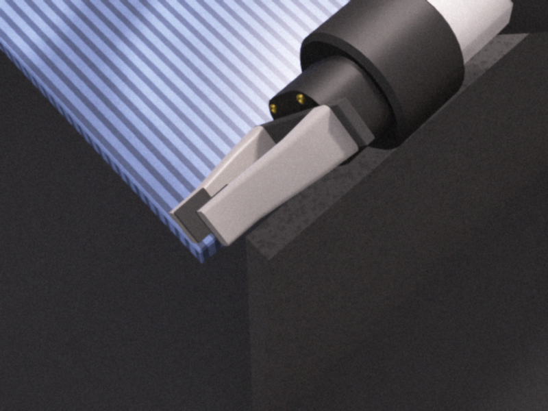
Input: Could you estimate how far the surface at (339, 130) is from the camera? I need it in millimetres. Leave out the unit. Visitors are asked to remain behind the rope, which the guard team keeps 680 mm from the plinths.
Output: 349
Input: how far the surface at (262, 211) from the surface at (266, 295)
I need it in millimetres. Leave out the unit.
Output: 193
